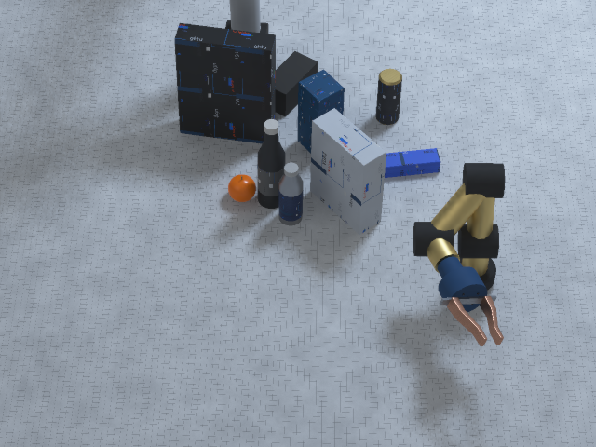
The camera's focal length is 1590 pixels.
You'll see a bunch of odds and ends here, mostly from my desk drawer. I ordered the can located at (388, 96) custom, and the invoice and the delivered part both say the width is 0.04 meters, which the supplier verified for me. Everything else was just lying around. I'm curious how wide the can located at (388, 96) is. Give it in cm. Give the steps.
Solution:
True span ≈ 4.0 cm, as given
Answer: 4.0 cm
